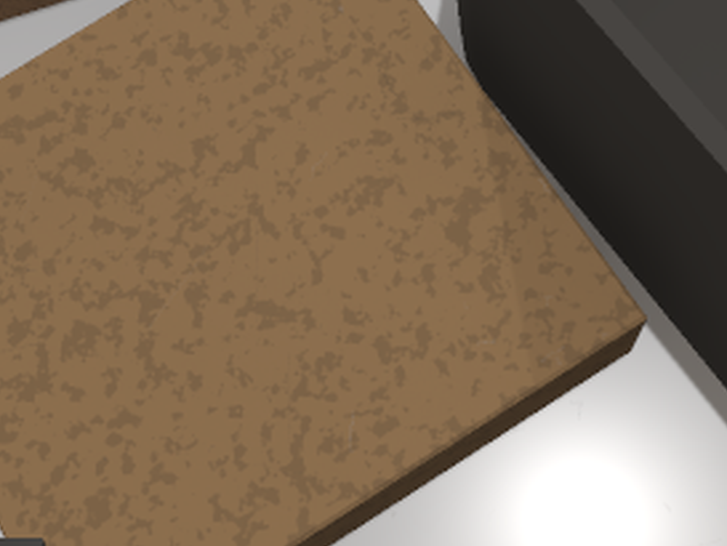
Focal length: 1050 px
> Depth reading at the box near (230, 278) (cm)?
20 cm
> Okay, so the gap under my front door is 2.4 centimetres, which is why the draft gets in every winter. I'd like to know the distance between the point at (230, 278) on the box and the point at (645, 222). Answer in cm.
7.8 cm
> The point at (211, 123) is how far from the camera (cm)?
21 cm
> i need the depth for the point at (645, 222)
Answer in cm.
19.2 cm
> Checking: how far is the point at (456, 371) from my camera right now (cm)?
18.9 cm
